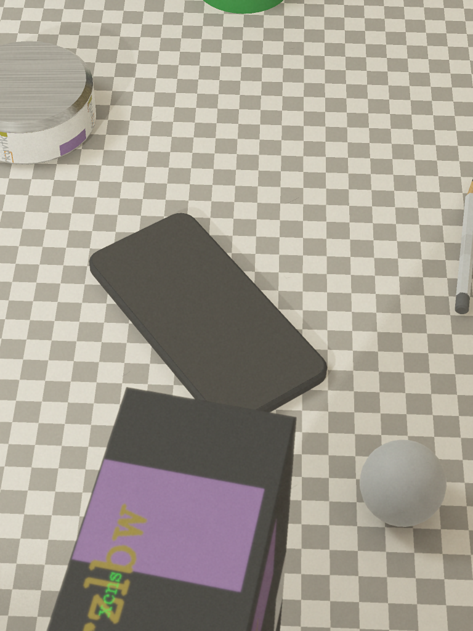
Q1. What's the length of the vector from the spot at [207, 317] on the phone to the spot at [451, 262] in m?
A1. 0.151

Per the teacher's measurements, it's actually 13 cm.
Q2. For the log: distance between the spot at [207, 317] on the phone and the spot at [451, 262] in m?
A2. 0.13

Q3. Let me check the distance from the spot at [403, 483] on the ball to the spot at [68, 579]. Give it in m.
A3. 0.232

